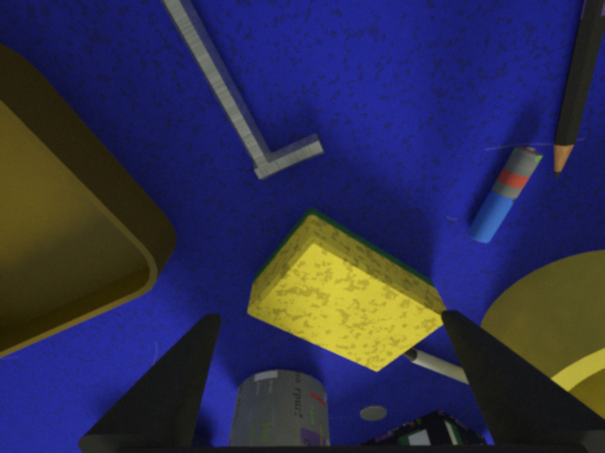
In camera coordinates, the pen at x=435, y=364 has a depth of 0.2 metres.
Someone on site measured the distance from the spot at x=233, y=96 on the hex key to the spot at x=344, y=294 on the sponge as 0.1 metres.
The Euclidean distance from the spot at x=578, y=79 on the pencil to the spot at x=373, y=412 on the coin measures 0.26 metres.
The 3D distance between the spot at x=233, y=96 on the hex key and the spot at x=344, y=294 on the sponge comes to 0.1 metres.
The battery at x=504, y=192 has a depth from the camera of 0.14 metres.
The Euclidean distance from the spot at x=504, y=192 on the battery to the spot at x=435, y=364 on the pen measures 0.13 metres.
